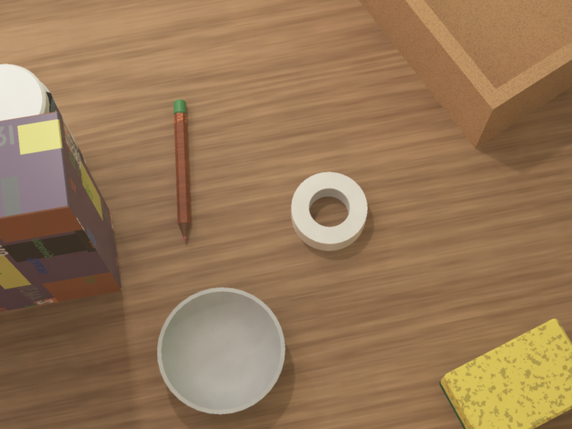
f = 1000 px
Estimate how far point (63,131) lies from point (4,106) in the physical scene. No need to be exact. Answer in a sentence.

Between point (4,106) and point (63,131), the distance is 3 inches.

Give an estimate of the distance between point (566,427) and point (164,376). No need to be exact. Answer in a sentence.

The Euclidean distance from point (566,427) to point (164,376) measures 12 inches.

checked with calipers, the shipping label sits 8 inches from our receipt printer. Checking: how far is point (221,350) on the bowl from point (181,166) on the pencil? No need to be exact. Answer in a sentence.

Point (221,350) on the bowl and point (181,166) on the pencil are 6 inches apart.

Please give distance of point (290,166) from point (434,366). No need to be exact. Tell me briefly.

Straight-line distance, point (290,166) to point (434,366): 8 inches.

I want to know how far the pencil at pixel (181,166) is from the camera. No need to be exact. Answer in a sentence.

Seen from the camera, the pencil at pixel (181,166) lies at a depth of 31 inches.

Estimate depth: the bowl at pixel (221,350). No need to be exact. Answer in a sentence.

The distance between the lens and the bowl at pixel (221,350) is 30 inches.

